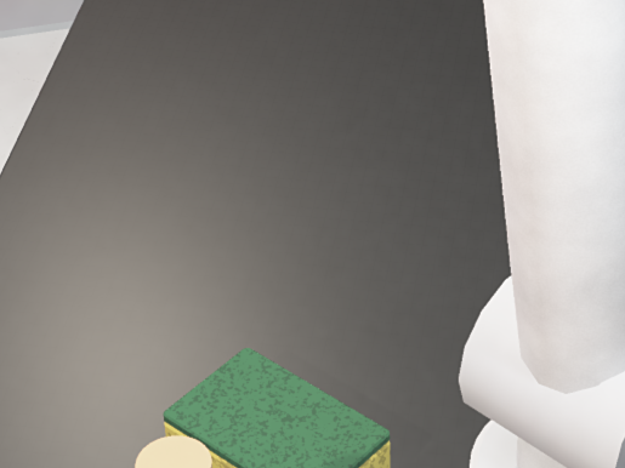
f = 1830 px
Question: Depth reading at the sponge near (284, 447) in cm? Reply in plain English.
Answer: About 89.8 cm.

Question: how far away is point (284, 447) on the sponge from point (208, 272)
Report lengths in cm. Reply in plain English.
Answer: ~18.8 cm

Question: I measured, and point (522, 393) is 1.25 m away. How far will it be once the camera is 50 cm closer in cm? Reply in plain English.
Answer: That comes to 75 cm.

